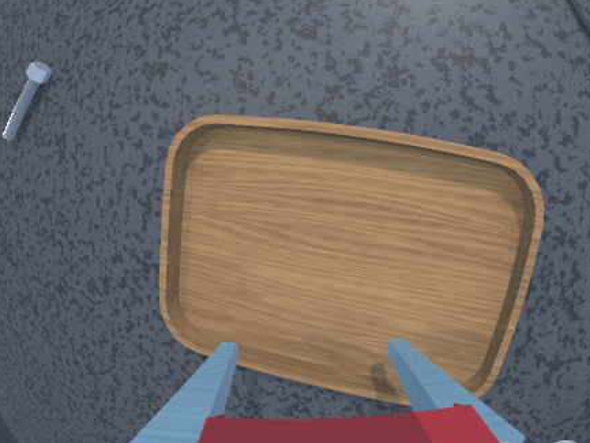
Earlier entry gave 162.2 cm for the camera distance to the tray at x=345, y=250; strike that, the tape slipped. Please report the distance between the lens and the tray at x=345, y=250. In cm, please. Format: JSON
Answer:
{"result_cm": 18.8}
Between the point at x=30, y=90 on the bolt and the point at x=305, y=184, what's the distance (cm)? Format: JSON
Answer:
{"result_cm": 24.1}
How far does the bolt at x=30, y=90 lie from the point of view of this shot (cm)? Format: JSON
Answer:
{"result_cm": 22.5}
